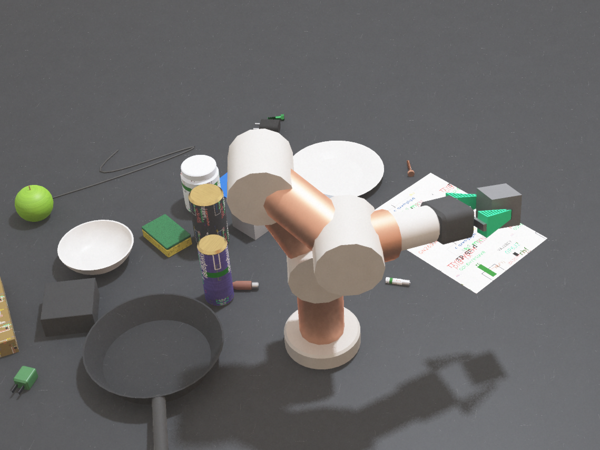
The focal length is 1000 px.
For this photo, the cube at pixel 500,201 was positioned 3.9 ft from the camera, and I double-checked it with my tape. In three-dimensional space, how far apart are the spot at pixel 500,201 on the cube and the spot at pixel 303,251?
Approximately 0.8 ft
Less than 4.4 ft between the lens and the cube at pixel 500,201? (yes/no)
Yes
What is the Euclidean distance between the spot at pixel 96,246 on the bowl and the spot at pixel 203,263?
Approximately 0.8 ft
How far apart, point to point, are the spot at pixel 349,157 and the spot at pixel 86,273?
Approximately 1.6 ft
